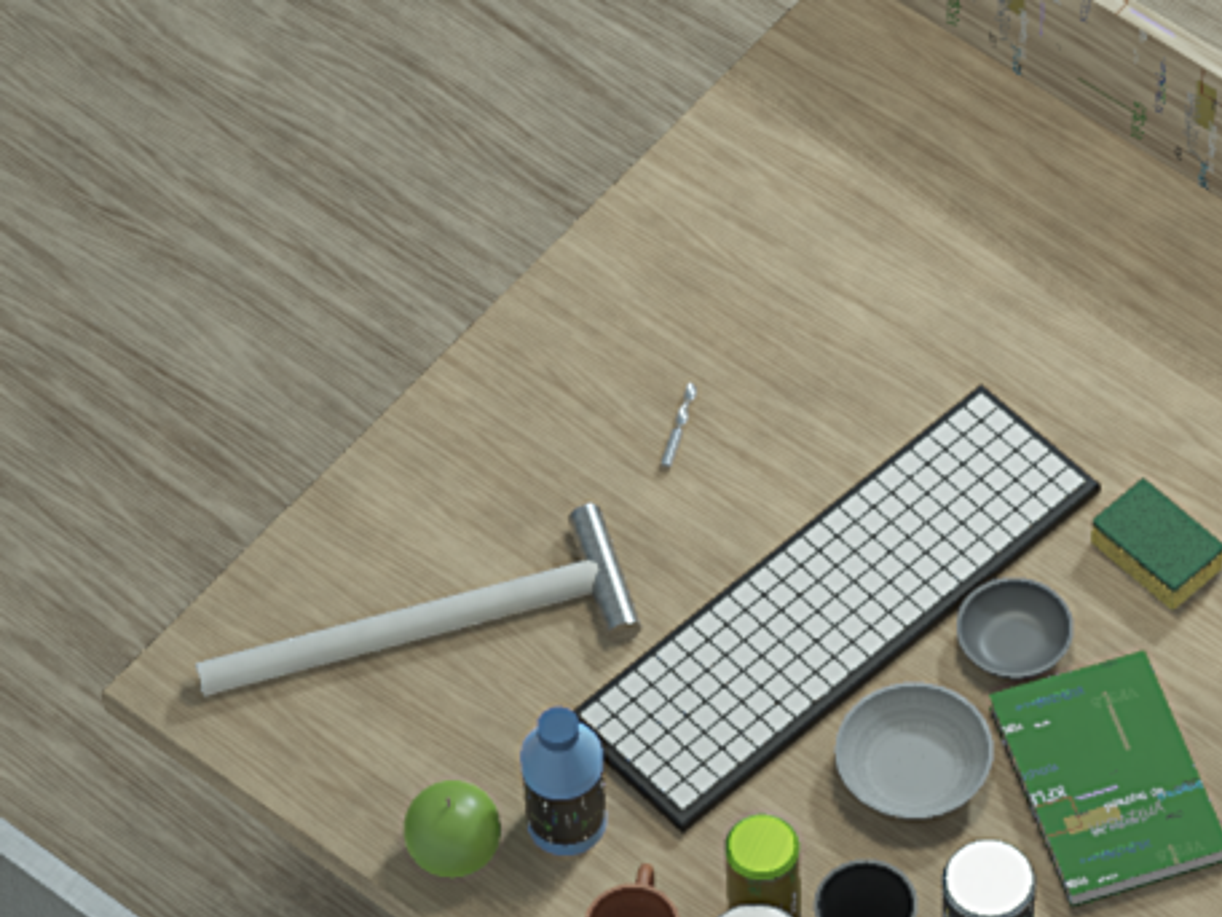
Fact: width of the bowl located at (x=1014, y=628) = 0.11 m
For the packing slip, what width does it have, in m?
0.11 m

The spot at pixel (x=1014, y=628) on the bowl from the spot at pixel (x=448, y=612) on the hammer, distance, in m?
~0.54 m

